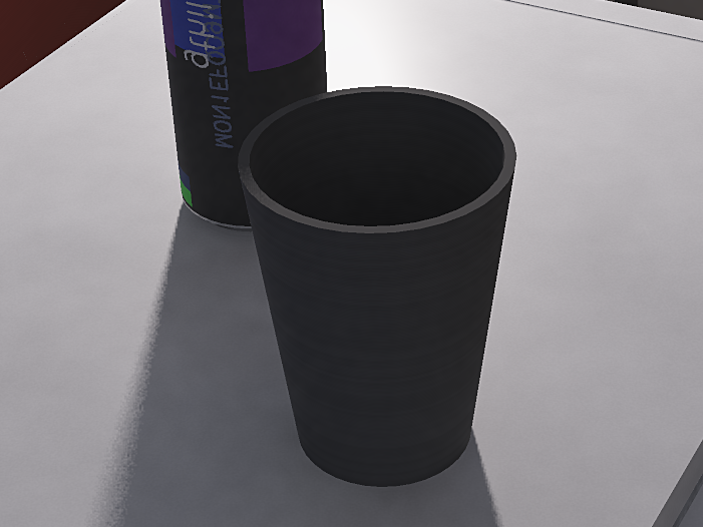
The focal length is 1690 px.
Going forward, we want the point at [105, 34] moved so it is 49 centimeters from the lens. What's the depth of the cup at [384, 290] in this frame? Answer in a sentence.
I'd say 42.2 centimeters.
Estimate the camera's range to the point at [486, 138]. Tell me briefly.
Depth: 45.2 centimeters.
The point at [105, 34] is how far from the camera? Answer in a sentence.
The camera is 70.2 centimeters from the point at [105, 34].
